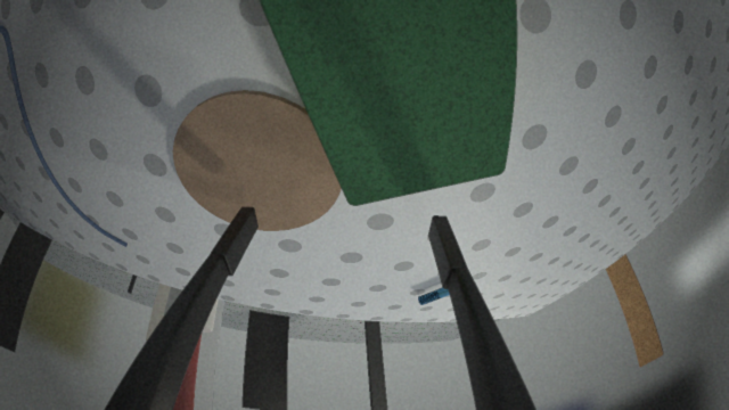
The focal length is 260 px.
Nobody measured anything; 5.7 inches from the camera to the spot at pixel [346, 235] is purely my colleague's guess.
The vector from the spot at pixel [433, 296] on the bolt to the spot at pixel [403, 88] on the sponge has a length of 9.7 inches.
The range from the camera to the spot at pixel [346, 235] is 7.4 inches.
